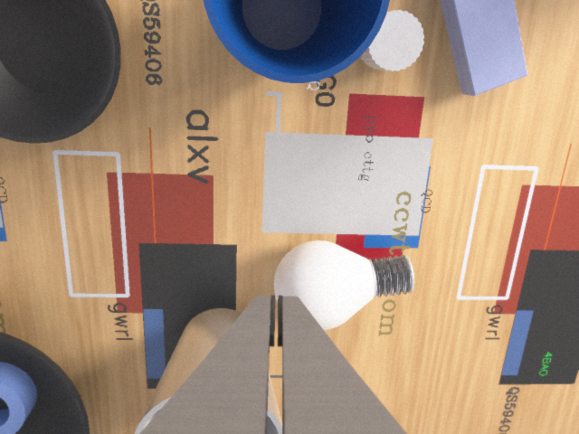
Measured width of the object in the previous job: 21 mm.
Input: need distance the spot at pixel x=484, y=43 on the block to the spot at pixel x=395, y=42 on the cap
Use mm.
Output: 56 mm.
